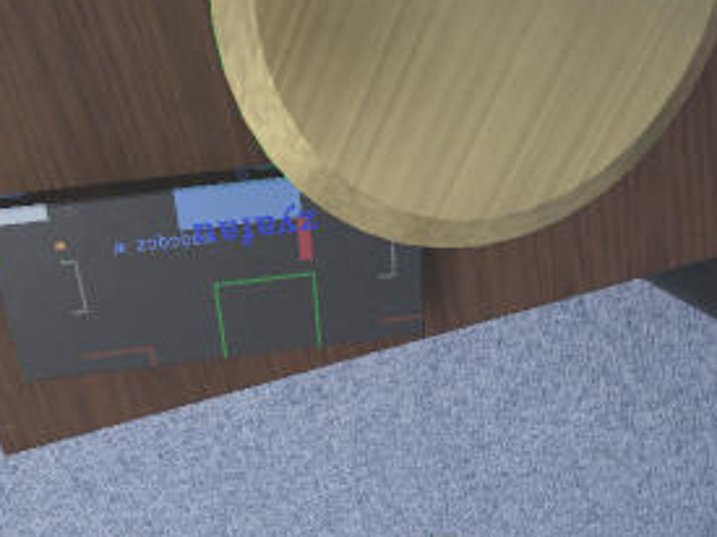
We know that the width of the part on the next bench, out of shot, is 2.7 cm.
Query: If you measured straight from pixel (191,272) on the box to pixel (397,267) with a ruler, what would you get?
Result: 5.4 cm
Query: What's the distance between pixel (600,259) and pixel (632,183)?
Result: 2.3 cm
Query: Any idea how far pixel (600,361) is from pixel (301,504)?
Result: 42.9 cm
